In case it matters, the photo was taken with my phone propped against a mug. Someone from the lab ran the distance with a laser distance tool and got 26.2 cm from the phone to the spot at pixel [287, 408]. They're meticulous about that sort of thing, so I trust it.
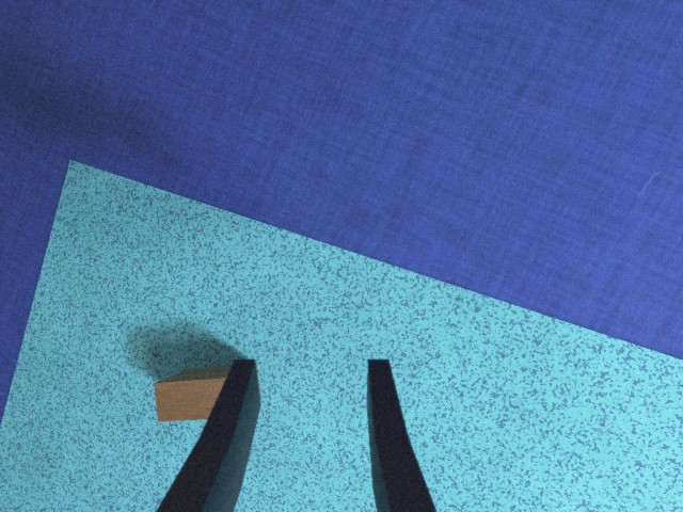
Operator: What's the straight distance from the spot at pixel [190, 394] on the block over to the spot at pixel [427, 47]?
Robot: 25.2 cm
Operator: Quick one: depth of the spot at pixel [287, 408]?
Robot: 26.2 cm
